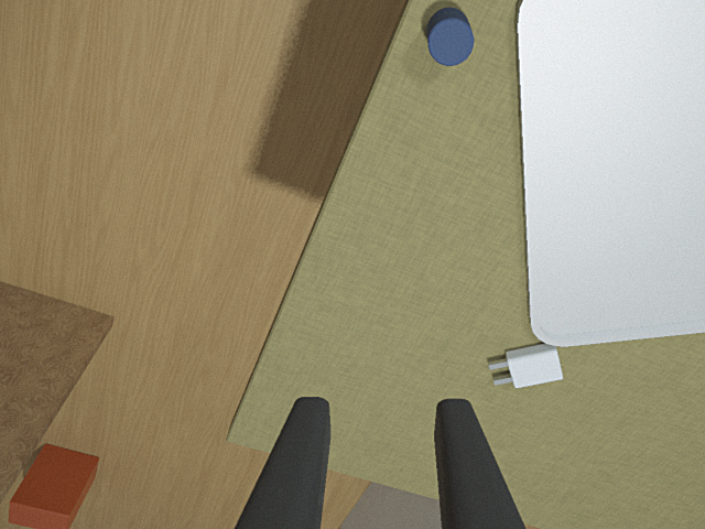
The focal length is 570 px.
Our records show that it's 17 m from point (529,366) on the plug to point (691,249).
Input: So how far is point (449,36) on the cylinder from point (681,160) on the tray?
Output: 20.2 cm
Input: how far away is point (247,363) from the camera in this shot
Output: 160.3 cm
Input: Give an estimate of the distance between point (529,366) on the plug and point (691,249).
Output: 17 m can't be right. It looks like about 17 cm.
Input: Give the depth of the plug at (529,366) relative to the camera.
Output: 51.9 cm
